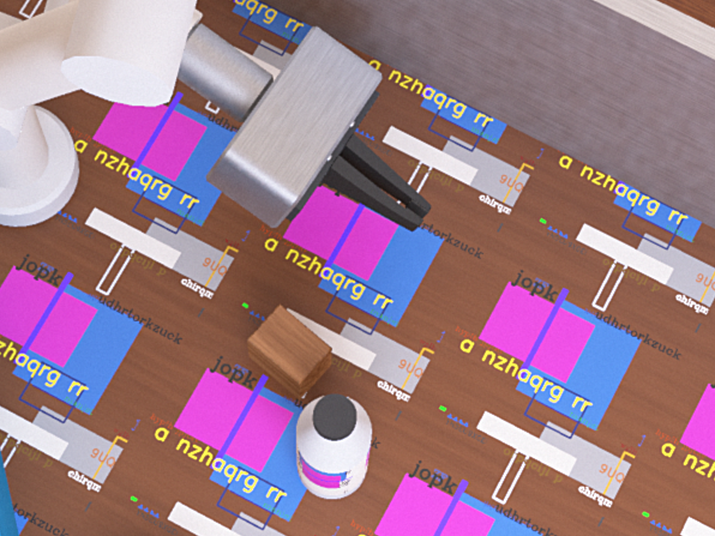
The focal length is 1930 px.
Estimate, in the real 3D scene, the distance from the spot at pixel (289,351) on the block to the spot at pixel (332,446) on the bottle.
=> Roughly 0.13 meters.
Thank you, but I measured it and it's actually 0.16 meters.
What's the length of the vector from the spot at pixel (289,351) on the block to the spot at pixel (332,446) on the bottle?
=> It comes to 0.16 meters.
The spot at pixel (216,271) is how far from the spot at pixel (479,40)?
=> 0.34 meters
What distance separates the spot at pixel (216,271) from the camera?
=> The depth is 1.87 meters.
